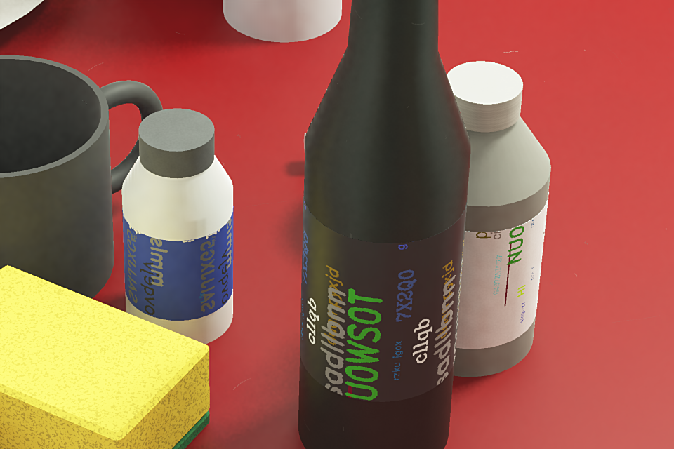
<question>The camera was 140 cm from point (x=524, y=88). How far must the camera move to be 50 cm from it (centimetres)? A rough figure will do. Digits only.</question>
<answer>90</answer>
